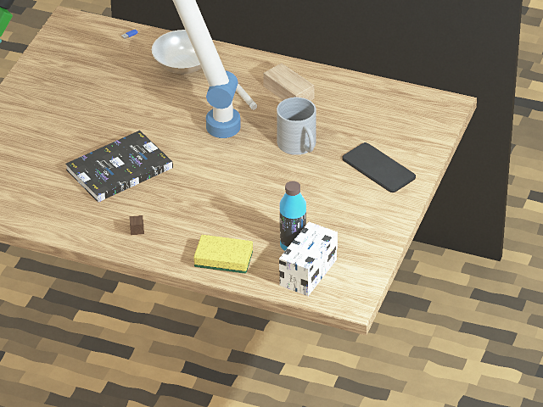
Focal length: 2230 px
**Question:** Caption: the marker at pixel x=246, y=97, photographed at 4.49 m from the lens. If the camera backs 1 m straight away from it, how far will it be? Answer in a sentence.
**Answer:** Going by the figure you gave, it's 5.49 m.

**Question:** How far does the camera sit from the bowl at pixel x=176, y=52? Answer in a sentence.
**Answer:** The bowl at pixel x=176, y=52 sits 4.61 m from the camera.

